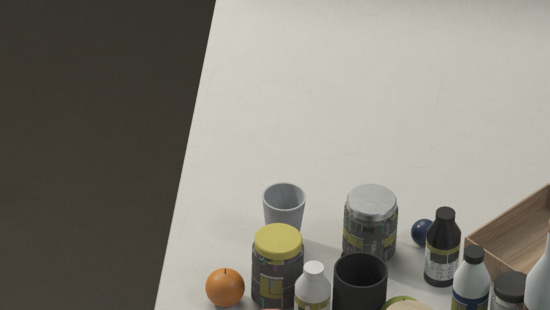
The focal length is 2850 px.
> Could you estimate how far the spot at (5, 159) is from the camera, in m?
5.67
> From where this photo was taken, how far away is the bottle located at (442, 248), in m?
4.31
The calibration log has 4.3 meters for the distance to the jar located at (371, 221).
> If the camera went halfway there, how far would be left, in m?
2.15
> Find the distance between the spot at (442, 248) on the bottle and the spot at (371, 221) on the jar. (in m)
0.12
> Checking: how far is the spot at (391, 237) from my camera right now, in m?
4.34
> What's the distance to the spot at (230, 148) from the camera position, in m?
4.57
